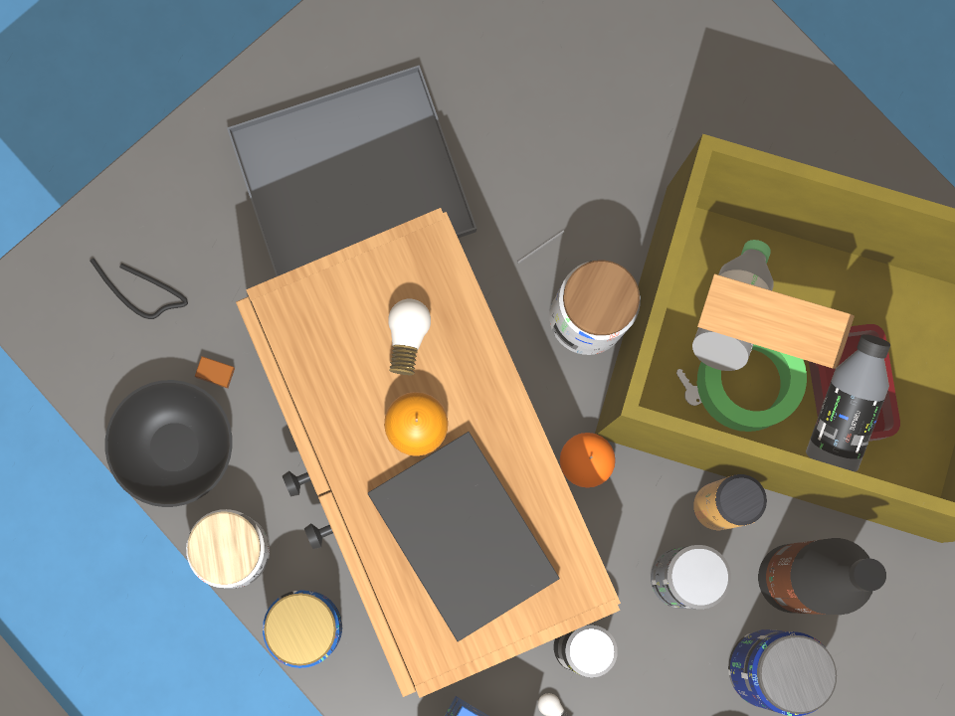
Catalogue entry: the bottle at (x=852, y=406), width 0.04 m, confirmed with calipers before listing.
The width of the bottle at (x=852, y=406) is 0.04 m.
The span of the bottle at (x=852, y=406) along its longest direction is 0.1 m.
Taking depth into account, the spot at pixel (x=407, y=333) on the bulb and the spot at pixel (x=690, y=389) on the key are 0.3 m apart.
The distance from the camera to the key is 1.41 m.
